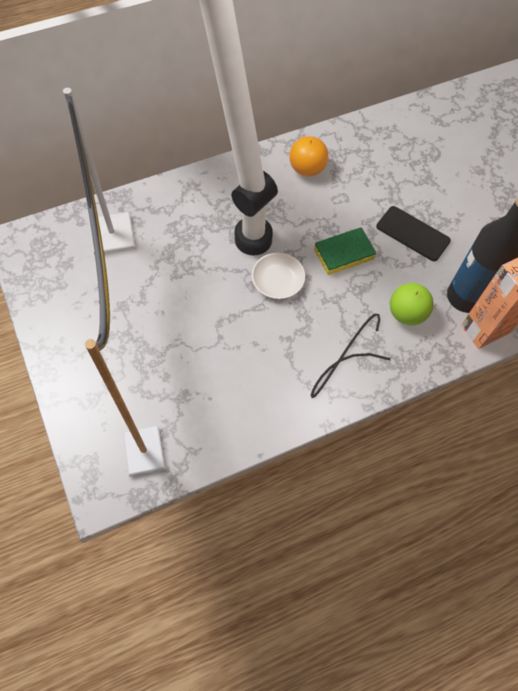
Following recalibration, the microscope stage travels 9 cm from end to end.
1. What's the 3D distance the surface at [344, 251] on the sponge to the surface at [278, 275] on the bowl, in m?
0.14 meters
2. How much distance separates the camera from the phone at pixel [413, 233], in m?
1.28 meters
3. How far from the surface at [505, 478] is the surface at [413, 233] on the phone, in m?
1.03 meters
